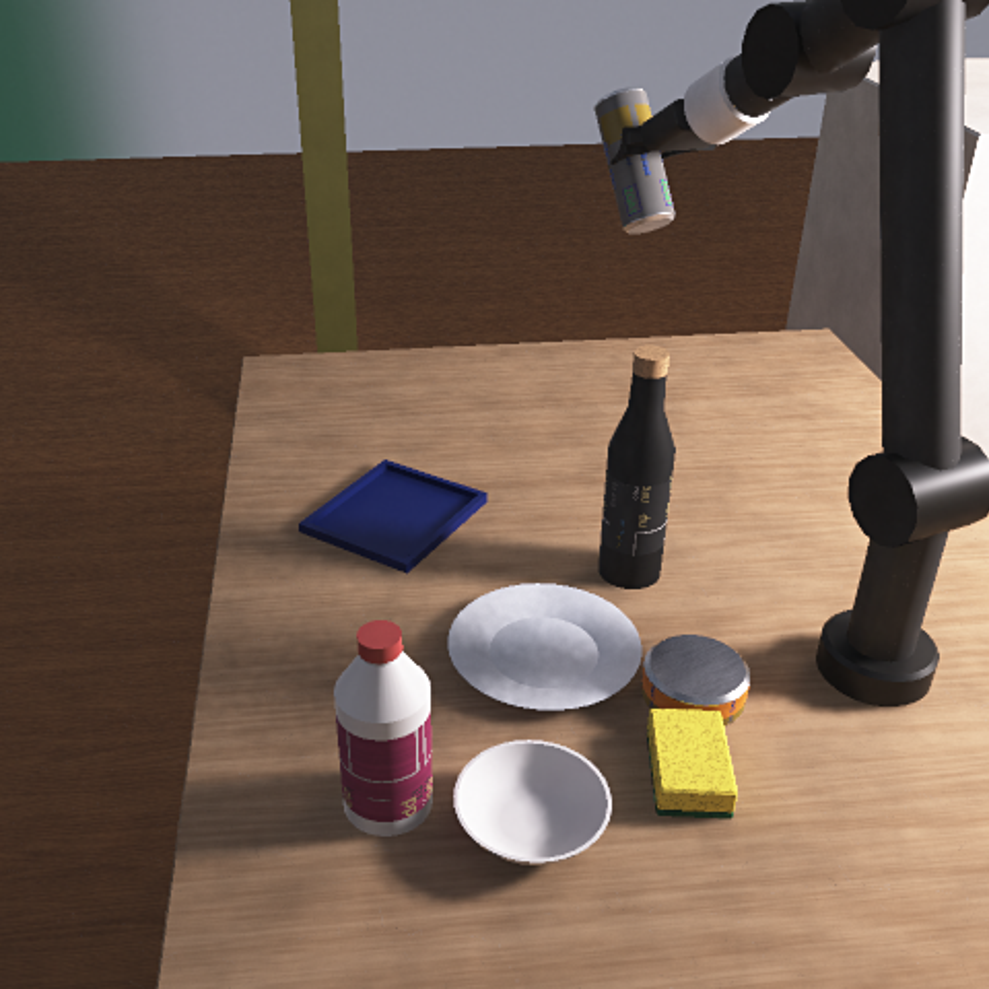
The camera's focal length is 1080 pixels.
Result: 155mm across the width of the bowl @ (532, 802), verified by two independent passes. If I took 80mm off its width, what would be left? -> 75mm.
